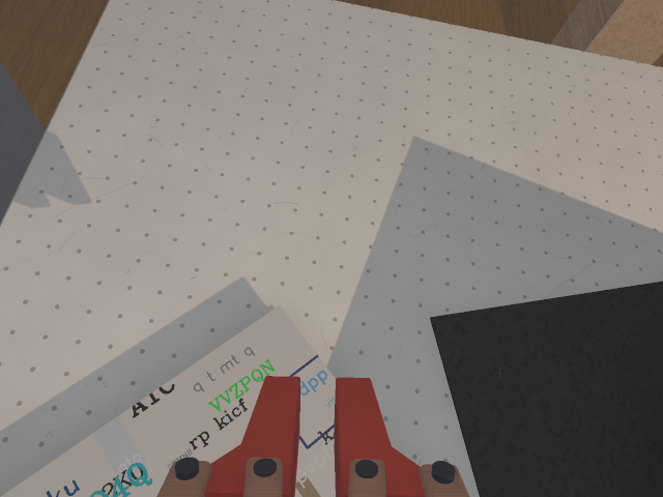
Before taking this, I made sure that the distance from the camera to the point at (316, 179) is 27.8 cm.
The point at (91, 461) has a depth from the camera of 19.1 cm.
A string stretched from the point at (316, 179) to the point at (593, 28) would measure 128.2 cm.
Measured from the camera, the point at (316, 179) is 27.8 cm away.
